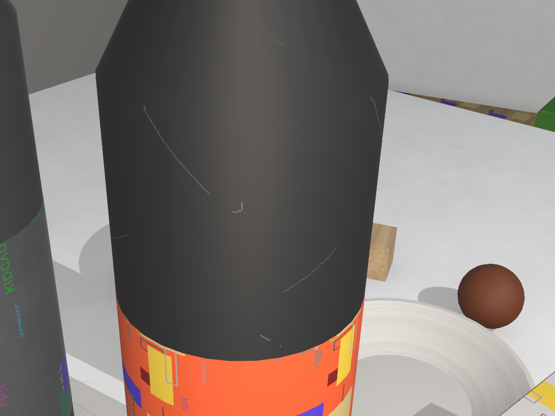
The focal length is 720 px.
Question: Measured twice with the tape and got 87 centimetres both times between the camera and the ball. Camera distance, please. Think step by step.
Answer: Depth ≈ 87.0 cm (given)
So the depth is 87.0 cm.
